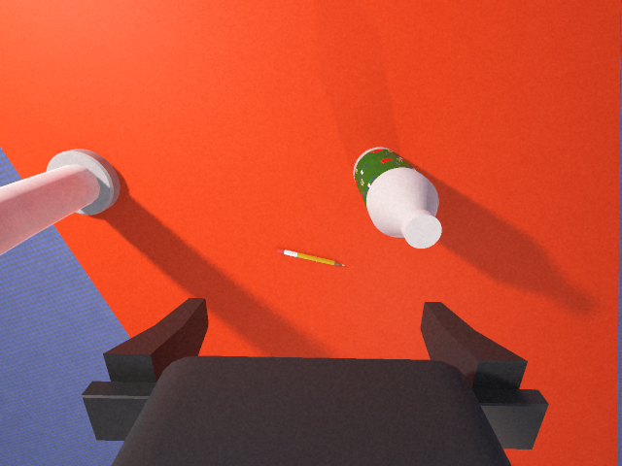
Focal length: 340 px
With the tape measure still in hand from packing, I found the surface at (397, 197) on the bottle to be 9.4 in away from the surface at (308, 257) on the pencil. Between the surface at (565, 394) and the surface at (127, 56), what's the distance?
35.3 in
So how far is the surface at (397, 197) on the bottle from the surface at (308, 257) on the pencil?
9.4 in
